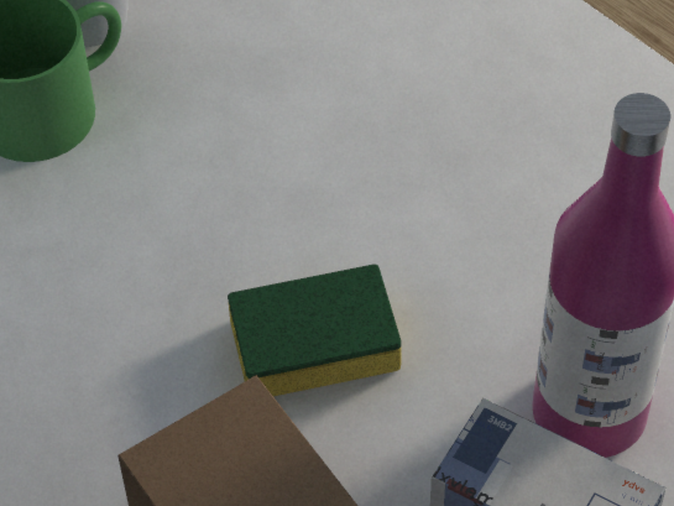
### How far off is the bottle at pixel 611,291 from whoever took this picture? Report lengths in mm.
~1100 mm

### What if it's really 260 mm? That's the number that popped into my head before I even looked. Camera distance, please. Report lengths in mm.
~1100 mm

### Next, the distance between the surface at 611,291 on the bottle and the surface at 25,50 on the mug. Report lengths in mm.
~537 mm

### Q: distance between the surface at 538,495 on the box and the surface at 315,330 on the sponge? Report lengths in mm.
~202 mm

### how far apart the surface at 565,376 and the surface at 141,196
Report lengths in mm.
~360 mm

